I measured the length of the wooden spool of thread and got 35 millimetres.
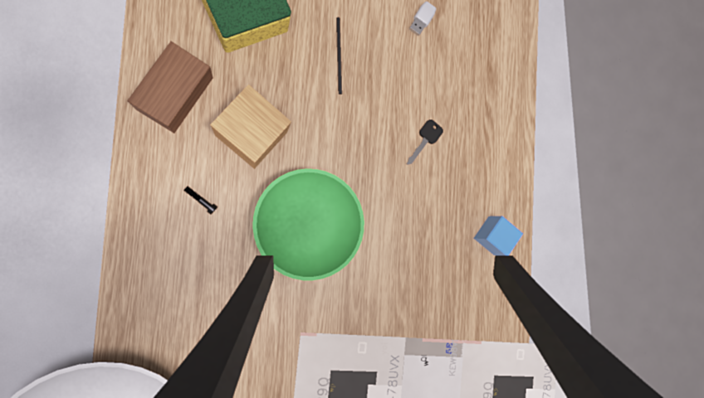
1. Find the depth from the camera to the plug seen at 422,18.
429 millimetres.
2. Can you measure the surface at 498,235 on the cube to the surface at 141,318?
316 millimetres.
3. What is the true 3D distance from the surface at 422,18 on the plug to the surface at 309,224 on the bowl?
223 millimetres.
